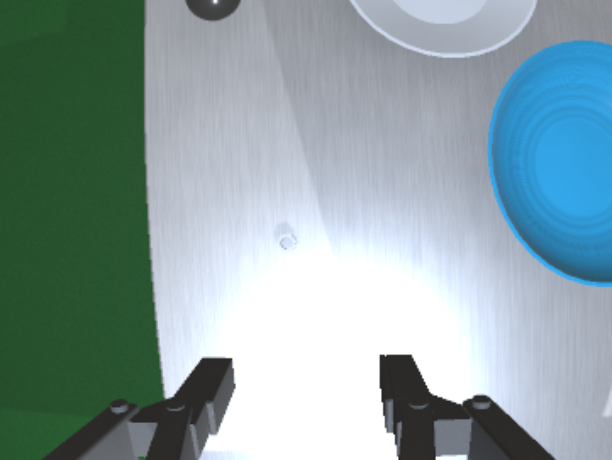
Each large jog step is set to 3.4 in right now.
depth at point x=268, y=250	15.9 in
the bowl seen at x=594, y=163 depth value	15.5 in
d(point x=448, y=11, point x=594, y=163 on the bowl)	6.4 in
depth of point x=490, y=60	15.8 in
